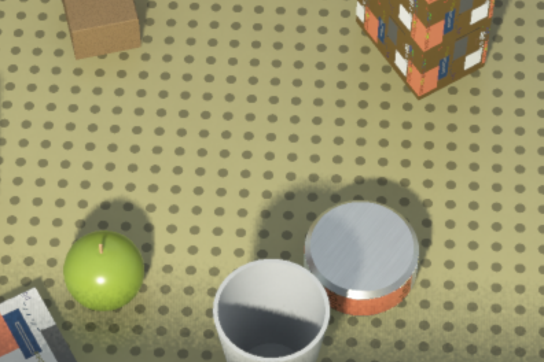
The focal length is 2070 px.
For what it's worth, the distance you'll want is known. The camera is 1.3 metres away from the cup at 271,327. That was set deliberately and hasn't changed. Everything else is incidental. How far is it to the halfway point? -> 0.65 metres
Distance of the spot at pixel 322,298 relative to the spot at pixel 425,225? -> ~0.15 metres
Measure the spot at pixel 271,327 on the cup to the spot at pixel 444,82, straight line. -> ~0.23 metres
